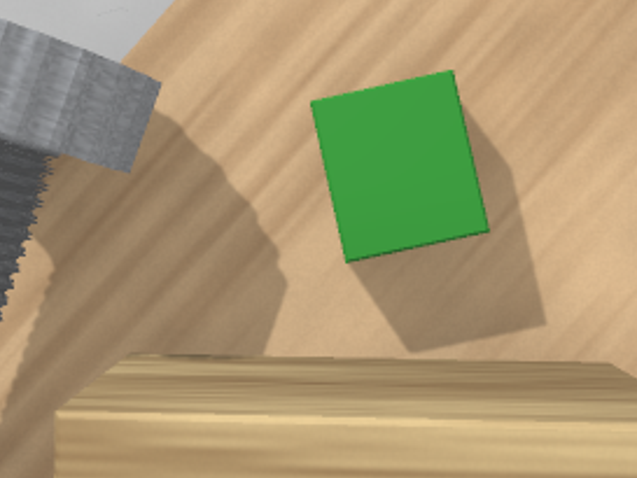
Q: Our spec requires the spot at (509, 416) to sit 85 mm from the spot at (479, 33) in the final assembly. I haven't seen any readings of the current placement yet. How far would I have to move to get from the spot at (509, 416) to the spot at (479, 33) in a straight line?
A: 96 mm
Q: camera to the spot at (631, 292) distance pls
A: 245 mm
